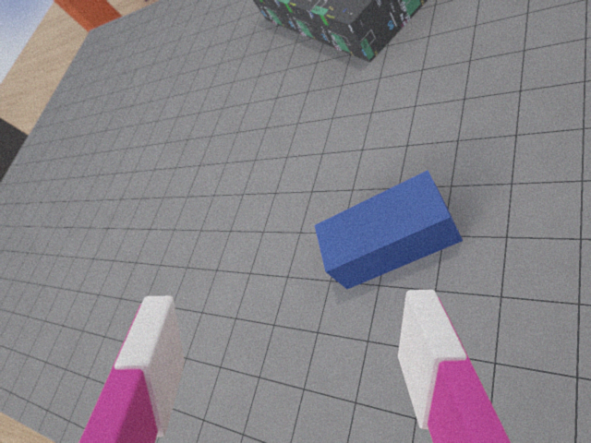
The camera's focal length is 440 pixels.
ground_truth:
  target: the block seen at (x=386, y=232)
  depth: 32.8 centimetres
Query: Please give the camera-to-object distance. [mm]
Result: According to the information above, 328 mm.
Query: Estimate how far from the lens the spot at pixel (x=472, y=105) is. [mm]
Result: 388 mm from the camera.
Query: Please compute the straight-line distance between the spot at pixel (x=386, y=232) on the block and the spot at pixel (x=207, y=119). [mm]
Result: Straight line: 359 mm.
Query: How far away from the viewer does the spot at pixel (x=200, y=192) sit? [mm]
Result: 532 mm.
